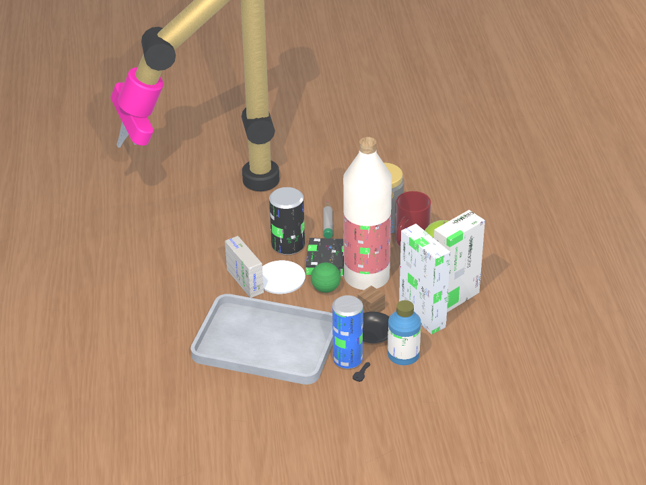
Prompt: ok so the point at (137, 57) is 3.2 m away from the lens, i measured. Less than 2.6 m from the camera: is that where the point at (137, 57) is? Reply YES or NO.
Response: NO

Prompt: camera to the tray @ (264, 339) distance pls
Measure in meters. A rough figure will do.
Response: That's 2.4 m.

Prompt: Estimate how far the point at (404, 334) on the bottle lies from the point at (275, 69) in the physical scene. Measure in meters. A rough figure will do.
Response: 1 m

